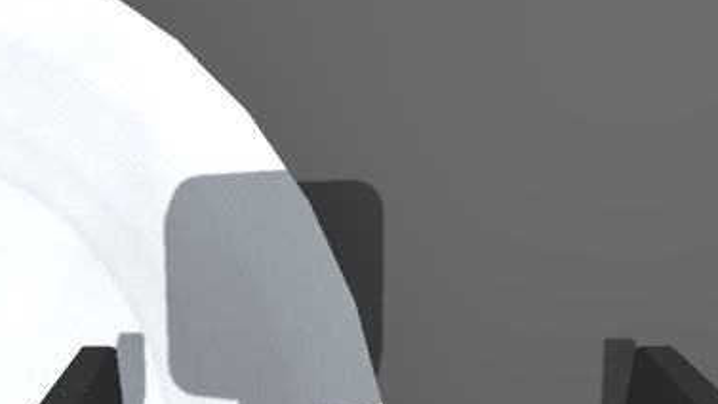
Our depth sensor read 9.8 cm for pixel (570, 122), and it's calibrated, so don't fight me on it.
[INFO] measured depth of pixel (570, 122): 9.8 cm
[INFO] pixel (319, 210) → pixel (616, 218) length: 4.5 cm
